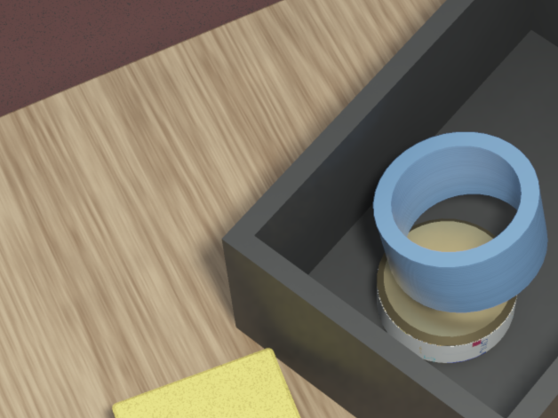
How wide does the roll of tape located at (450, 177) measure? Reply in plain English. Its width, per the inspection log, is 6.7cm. Based on your figure, 6.7cm.
